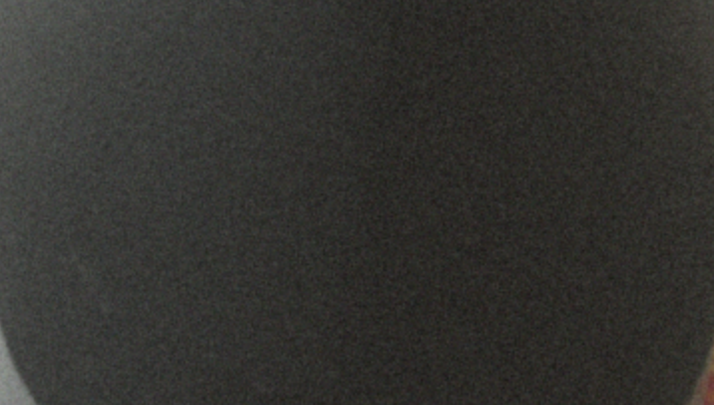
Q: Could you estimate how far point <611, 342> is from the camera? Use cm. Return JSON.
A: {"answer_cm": 66.7}
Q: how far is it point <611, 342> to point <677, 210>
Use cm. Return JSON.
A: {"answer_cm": 1.4}
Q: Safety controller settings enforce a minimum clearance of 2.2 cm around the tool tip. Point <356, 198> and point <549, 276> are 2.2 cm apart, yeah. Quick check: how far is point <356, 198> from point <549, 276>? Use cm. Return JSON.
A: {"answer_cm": 2.2}
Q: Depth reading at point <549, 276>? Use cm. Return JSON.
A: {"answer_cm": 64.8}
